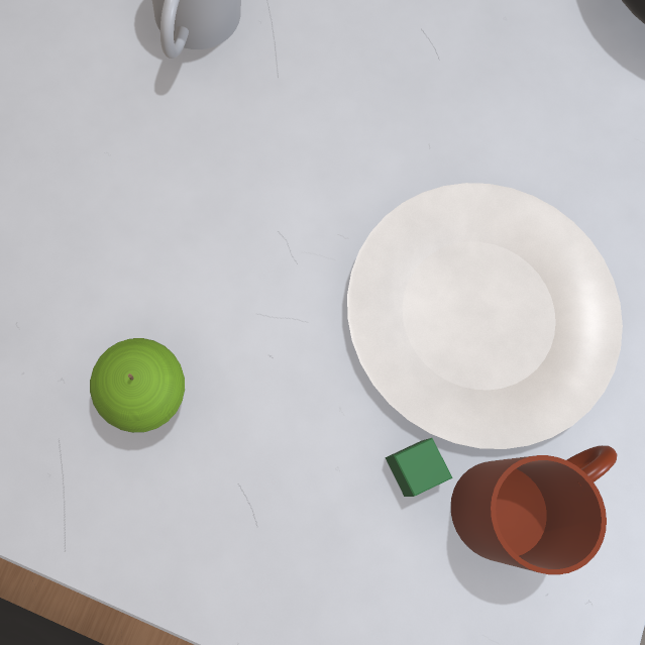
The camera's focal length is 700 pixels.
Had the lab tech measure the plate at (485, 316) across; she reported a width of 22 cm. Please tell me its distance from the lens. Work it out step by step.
Physical span = 22.0 cm (as stated)
Opposite edges: (385, 216), (584, 415)
Span in pixels = sqrt((584 - 385)^2 + (415 - 216)^2) = 281 px
Depth = focal length * physical span / span in pixels = 700 * 22.0 / 281 = 54.8 cm
